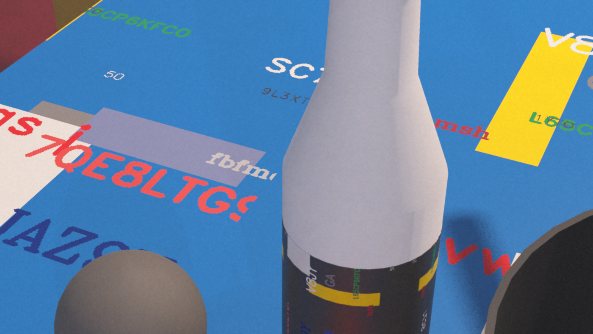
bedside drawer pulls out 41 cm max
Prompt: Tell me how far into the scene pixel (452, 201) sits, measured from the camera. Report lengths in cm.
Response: 57.6 centimeters

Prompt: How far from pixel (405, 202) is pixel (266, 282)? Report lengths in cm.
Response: 18.9 centimeters

